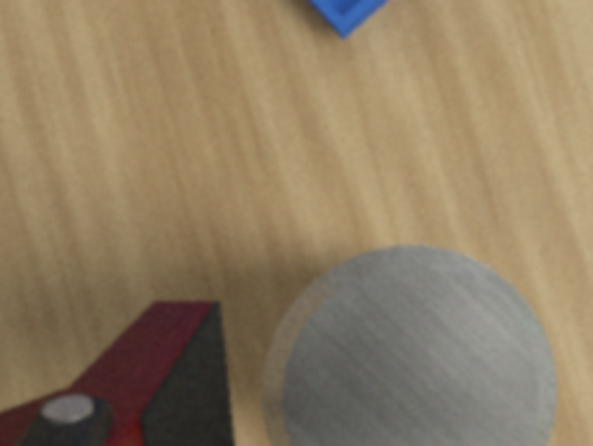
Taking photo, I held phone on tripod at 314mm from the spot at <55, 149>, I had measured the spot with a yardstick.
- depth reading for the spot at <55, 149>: 314mm
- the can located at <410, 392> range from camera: 170mm
